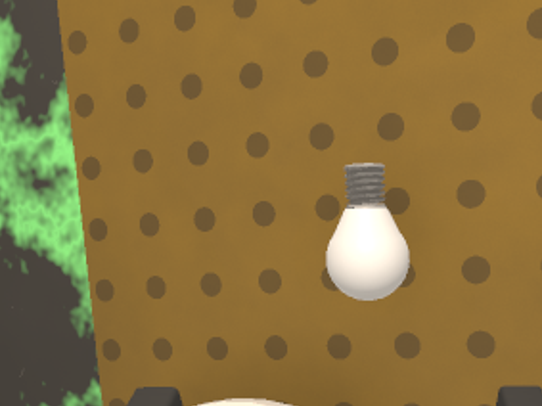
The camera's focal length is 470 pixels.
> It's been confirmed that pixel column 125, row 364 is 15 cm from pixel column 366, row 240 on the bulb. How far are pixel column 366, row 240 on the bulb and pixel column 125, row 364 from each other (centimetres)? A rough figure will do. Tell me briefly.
No need to estimate: it's 15 cm.
